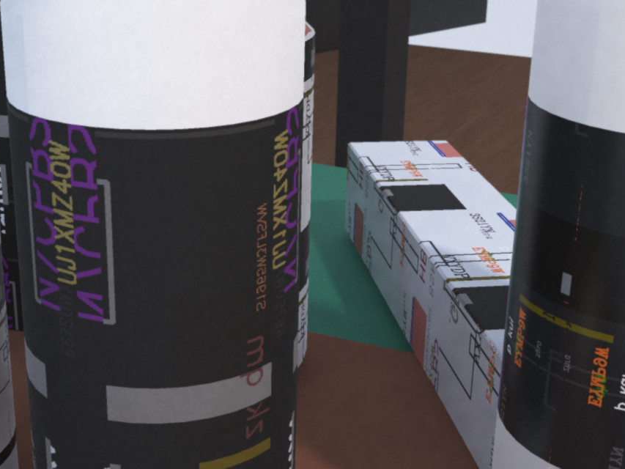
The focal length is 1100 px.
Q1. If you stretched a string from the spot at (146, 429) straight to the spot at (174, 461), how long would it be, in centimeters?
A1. ~1 cm

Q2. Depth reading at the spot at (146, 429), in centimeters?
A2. ~22.5 cm

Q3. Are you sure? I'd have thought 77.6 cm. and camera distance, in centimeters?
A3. ~22.5 cm

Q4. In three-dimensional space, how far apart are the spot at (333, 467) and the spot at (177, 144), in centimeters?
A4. ~13.3 cm

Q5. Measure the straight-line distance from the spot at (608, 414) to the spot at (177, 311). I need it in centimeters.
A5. ~9 cm

